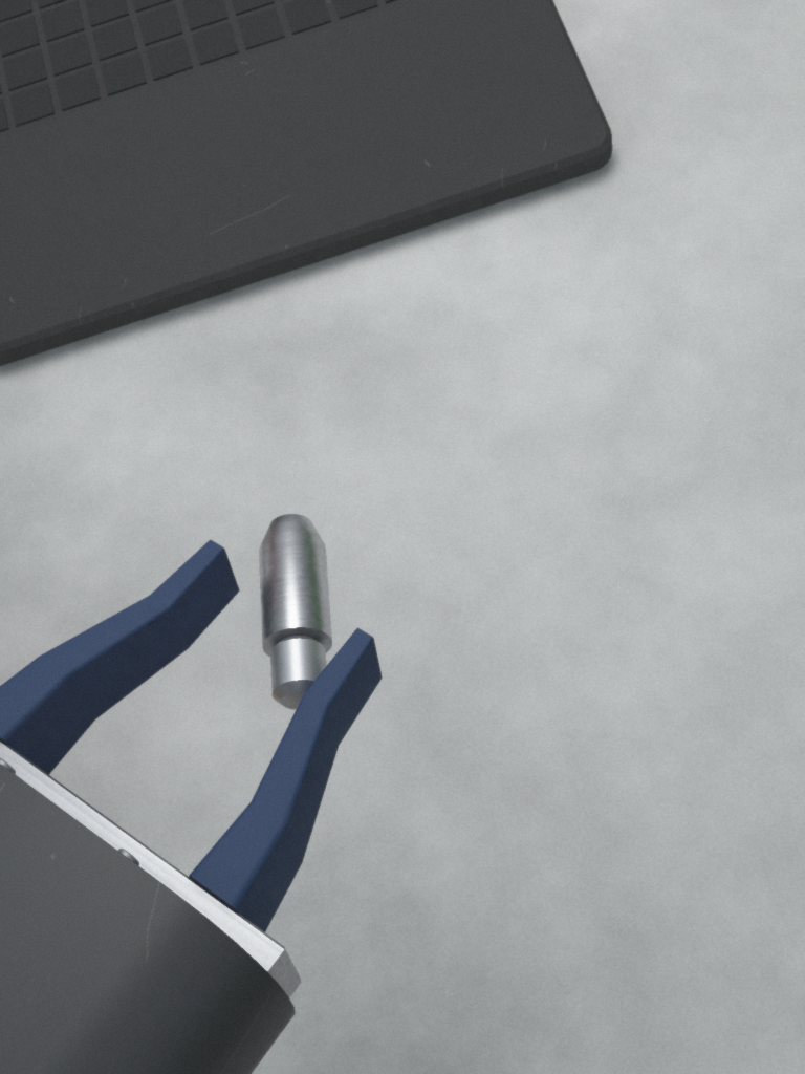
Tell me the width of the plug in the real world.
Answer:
Approximately 0.6 in.
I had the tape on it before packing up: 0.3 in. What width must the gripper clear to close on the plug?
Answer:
0.3 in.
